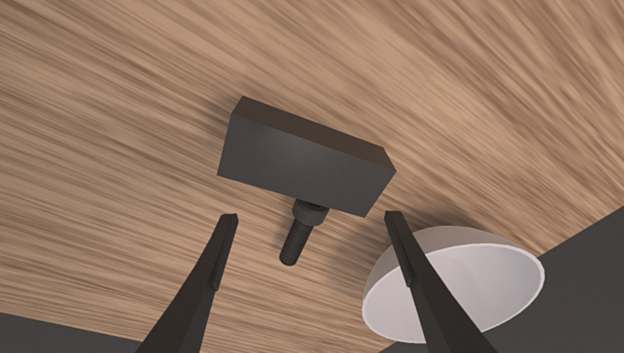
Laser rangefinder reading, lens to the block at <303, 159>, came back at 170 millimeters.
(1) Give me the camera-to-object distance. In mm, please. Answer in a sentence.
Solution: It's 170 millimeters, as stated.
